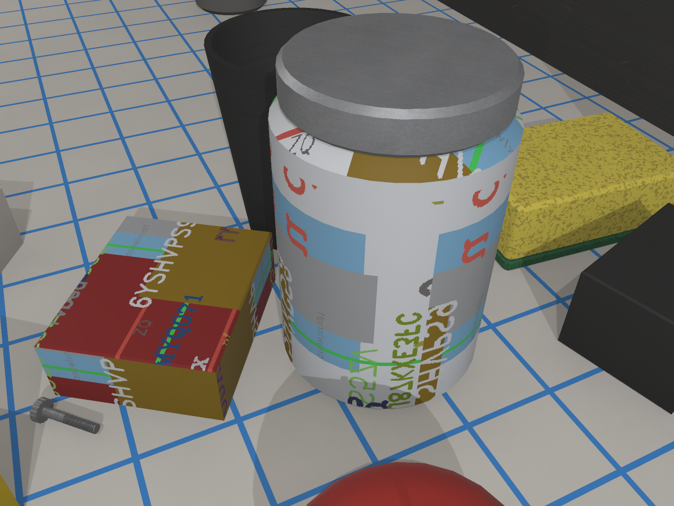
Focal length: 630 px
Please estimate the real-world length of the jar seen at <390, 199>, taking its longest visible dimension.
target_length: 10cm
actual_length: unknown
14.5cm.
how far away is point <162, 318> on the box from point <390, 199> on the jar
11.3cm.
